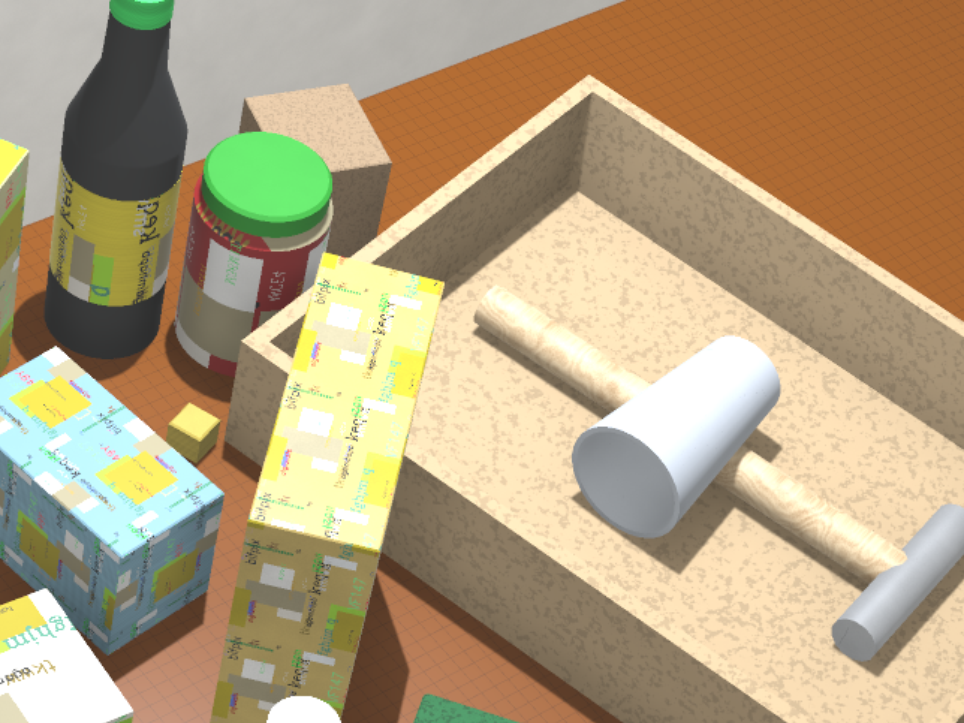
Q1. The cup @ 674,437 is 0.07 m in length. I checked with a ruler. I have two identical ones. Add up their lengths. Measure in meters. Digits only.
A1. 0.14

